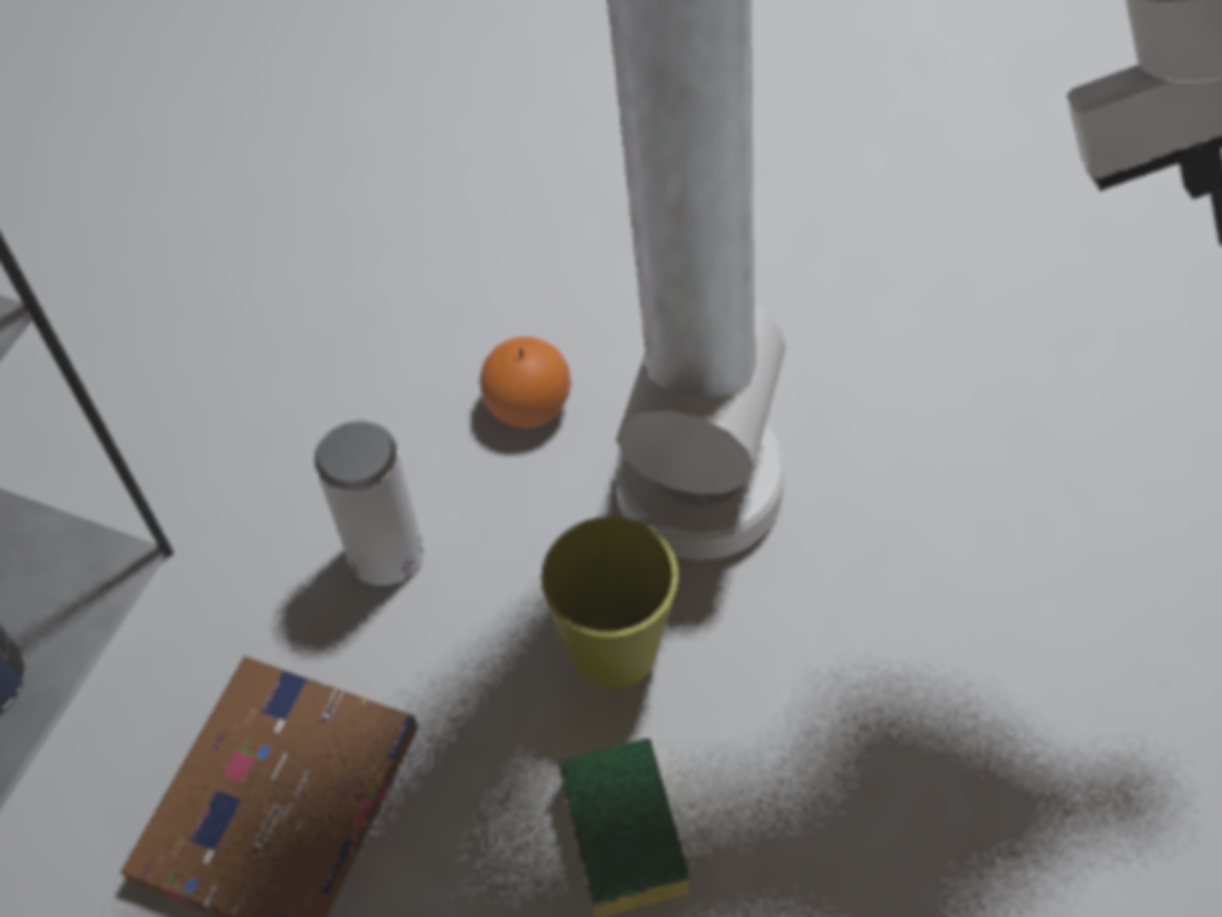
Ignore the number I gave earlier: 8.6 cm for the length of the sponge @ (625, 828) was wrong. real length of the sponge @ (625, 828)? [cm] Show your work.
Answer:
Depth ≈ 93.4 cm
Opposite edges: (604, 750), (644, 905)
Size in the image = √((644 - 604)² + (905 - 750)²) = 160 px
Focal length ≈ 1530 px
Physical size = depth · size in the image / focal length = 93.4 · 160 / 1530 = 9.8 cm
